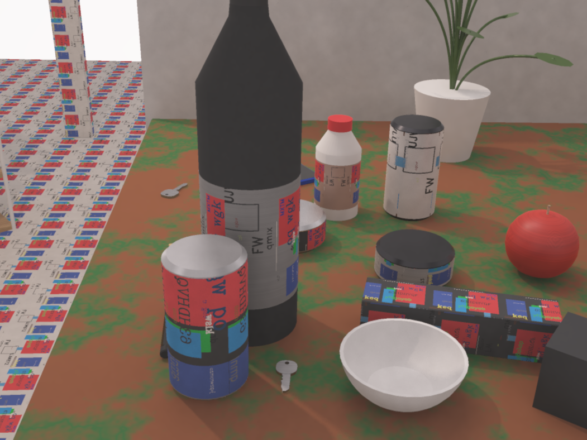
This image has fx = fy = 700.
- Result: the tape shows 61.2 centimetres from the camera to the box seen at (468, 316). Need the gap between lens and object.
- 61.2 centimetres
